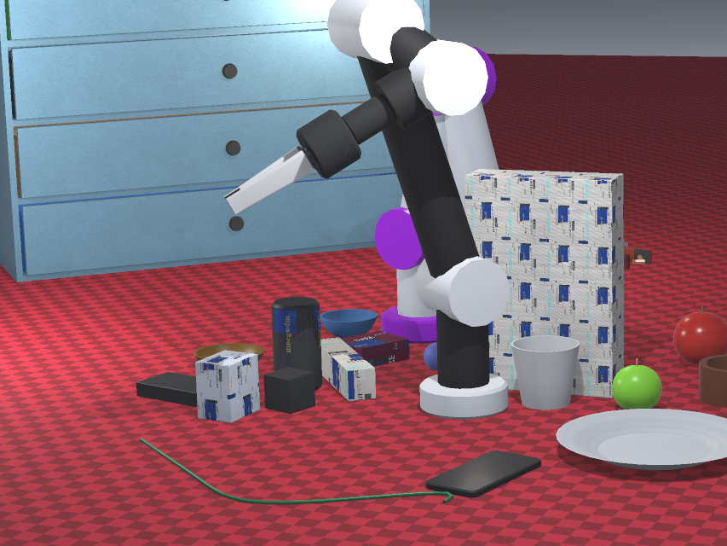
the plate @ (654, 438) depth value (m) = 2.35
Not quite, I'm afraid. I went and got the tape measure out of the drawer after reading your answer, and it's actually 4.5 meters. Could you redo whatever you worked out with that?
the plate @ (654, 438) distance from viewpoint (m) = 4.5
